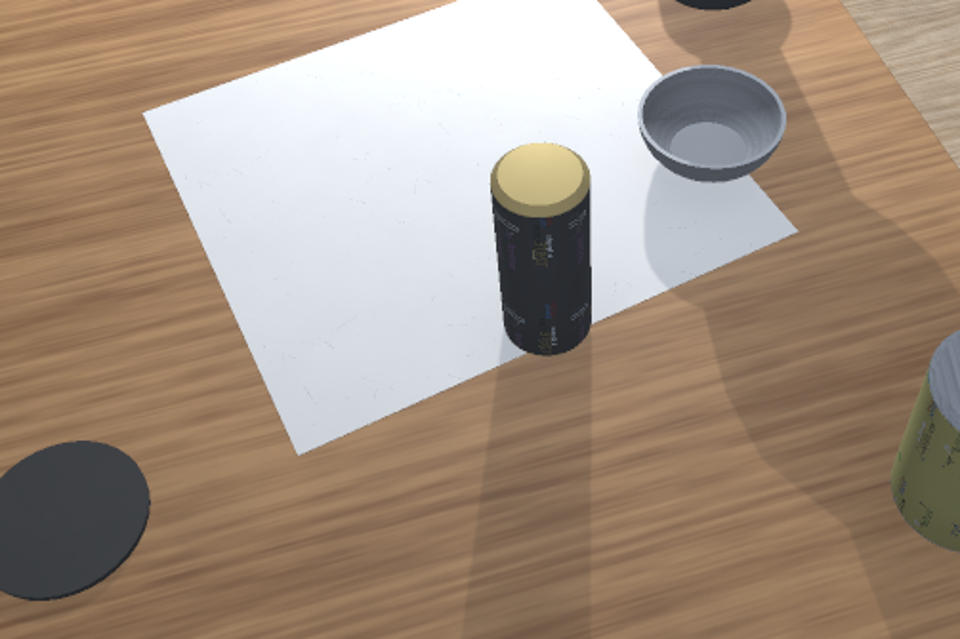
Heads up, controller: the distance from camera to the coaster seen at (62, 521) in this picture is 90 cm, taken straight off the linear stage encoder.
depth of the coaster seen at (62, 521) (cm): 90
